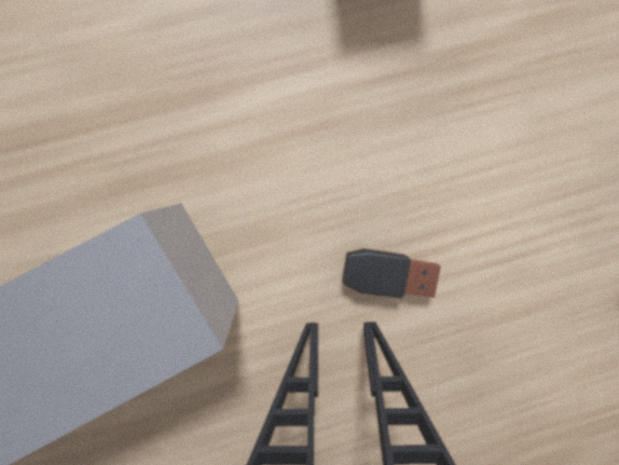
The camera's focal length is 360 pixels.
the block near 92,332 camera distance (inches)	3.5
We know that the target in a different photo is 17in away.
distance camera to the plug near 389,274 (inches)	4.8
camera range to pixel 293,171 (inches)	4.8
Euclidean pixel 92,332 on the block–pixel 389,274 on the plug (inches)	3.5
